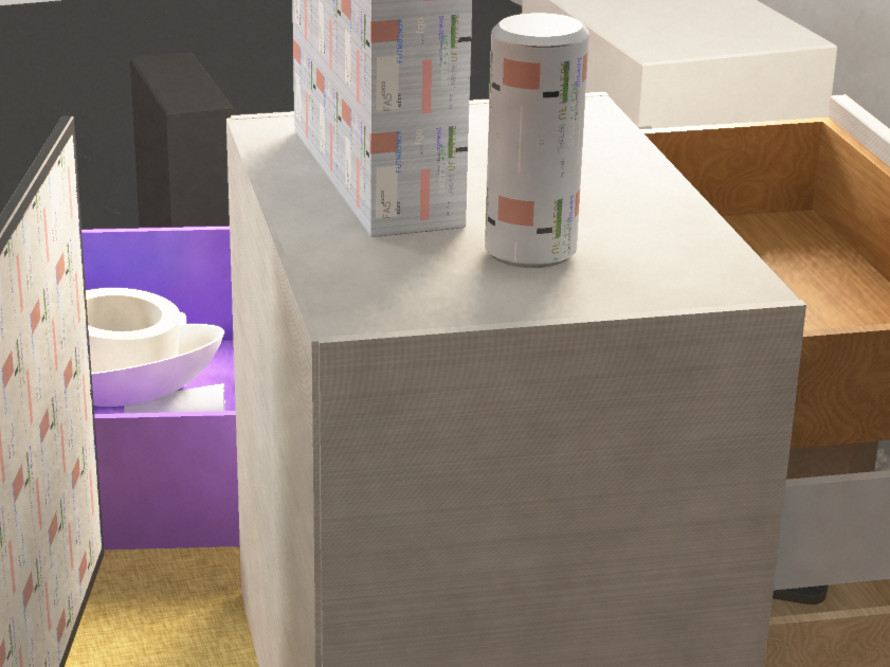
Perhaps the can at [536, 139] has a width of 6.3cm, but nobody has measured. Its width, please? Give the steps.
Depth ≈ 109.8 cm
Edge pixels: (488, 138), (582, 142)
Apparent size = √((582 - 488)² + (142 - 138)²) = 94 px
Focal length ≈ 1990 px
Physical size = depth × apparent size / focal length = 109.8 × 94 / 1990 = 5.2 cm
